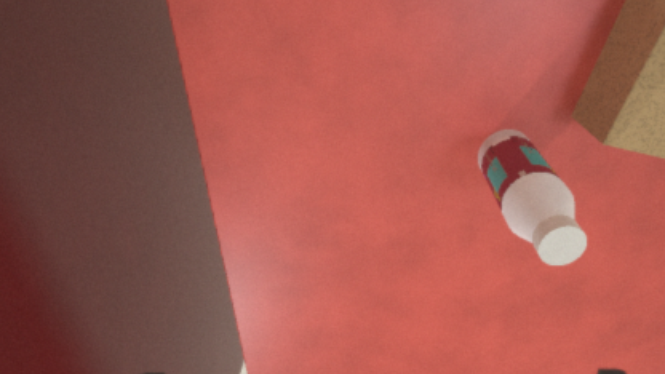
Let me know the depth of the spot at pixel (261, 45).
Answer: ~351 mm
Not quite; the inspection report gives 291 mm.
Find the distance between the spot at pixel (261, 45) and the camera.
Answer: 291 mm
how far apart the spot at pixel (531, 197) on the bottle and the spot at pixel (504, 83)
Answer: ~93 mm
